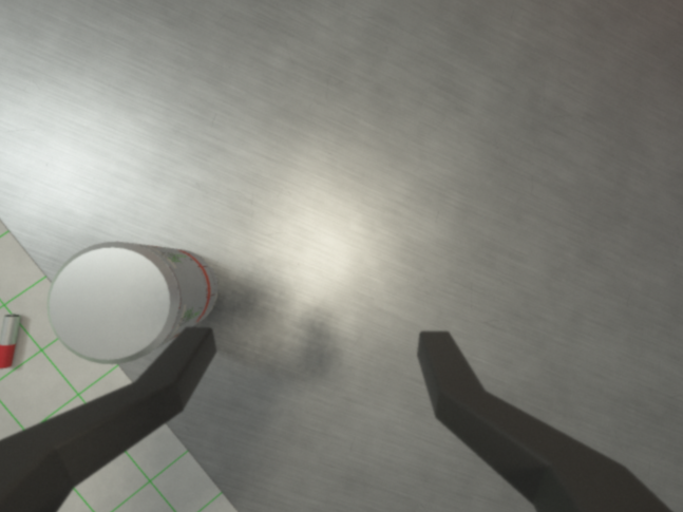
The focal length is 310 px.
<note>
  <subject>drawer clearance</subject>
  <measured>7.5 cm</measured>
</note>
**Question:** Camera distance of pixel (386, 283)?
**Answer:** 32.2 cm

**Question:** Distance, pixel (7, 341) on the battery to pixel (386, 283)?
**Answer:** 33.7 cm

